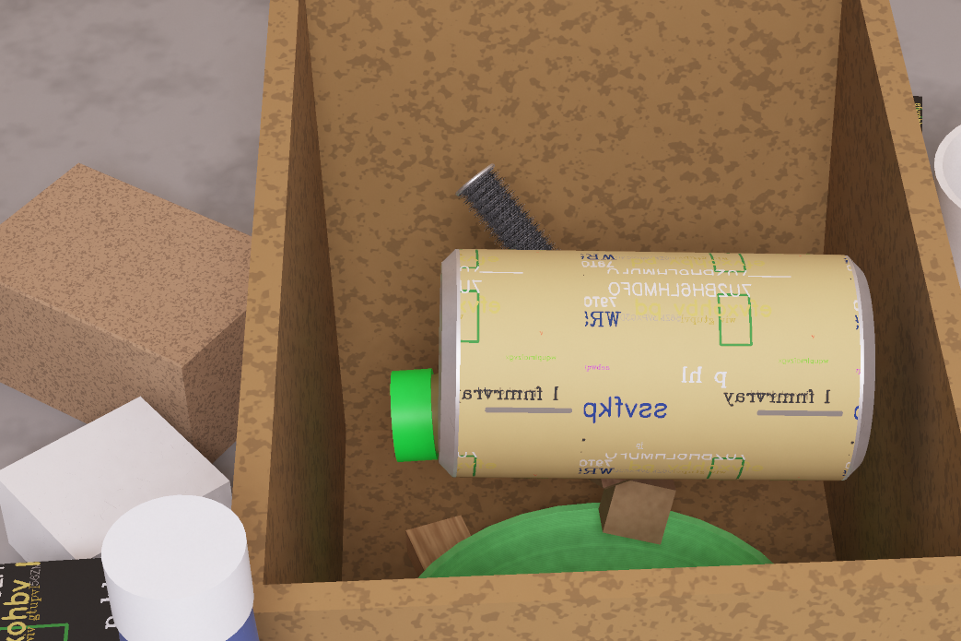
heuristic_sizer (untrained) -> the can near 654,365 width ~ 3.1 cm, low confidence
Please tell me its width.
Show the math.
Depth ≈ 72.5 cm
Edges: (655, 479), (658, 252)
Size in pixels = √((658 - 655)² + (479 - 252)²) = 227 px
Focal length ≈ 2530 px
Real size = depth × size in pixels / focal length = 72.5 × 227 / 2530 = 6.5 cm
